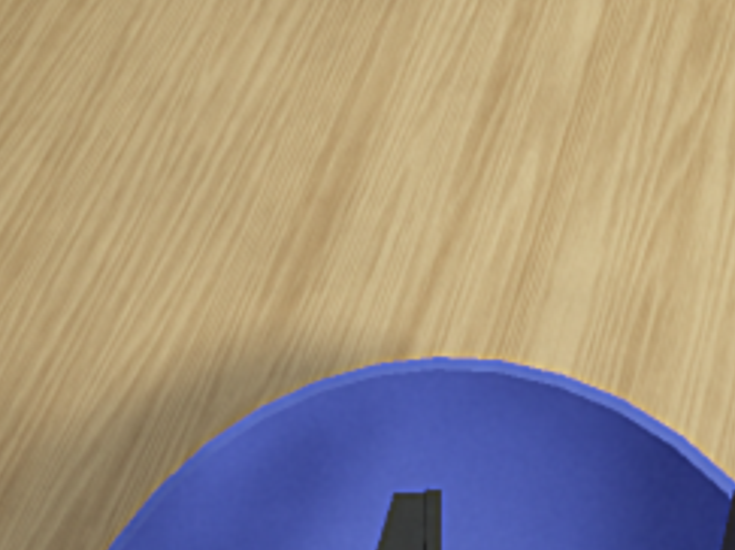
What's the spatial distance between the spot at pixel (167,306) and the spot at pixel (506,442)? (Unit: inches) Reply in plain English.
approx 5.4 inches
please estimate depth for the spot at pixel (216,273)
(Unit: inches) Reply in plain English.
Approximately 12.9 inches.
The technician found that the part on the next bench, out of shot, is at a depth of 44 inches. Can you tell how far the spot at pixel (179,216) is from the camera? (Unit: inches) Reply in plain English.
Estimated at 13.4 inches.
